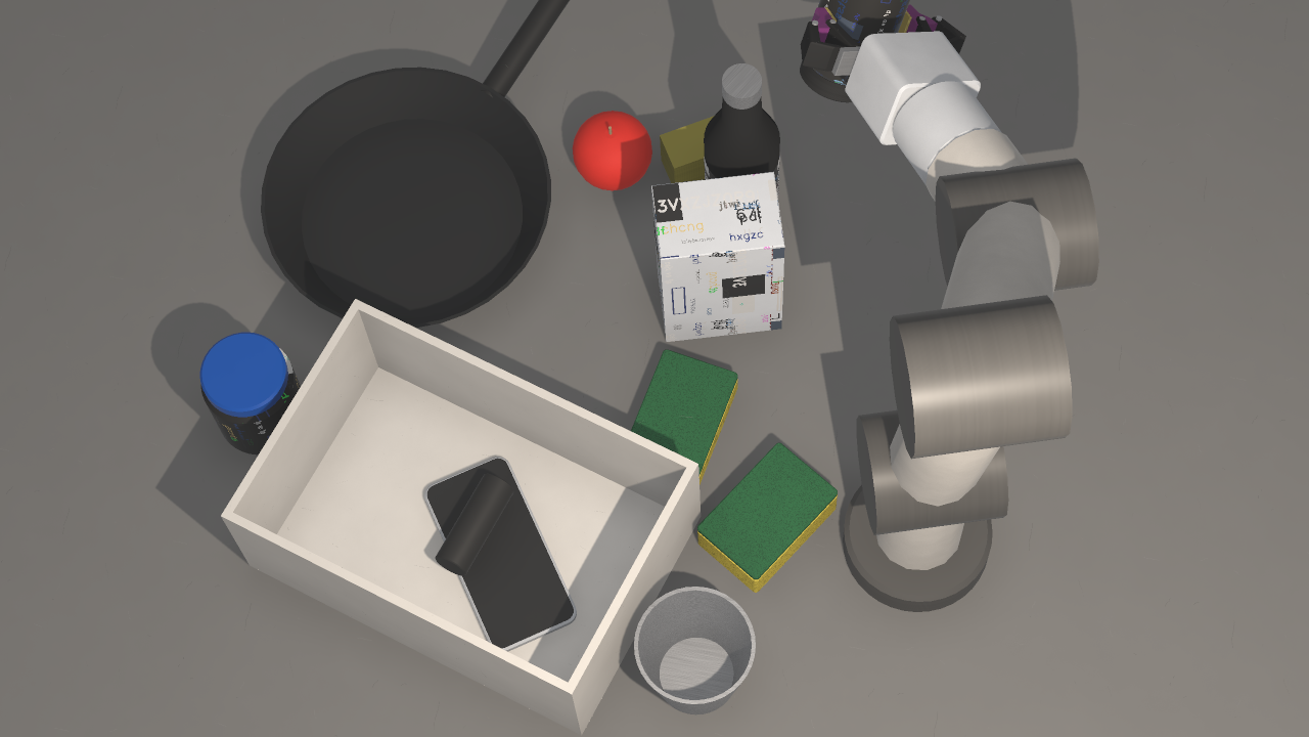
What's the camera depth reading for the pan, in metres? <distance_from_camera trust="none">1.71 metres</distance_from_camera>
In camera coordinates, the pan has a depth of 2.1 metres.
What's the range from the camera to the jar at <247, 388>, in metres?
The distance from the camera to the jar at <247, 388> is 1.94 metres.
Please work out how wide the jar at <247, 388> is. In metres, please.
Measured across, the jar at <247, 388> comes to 0.07 metres.
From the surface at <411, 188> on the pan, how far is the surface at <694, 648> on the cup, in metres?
The direct distance between the surface at <411, 188> on the pan and the surface at <694, 648> on the cup works out to 0.47 metres.
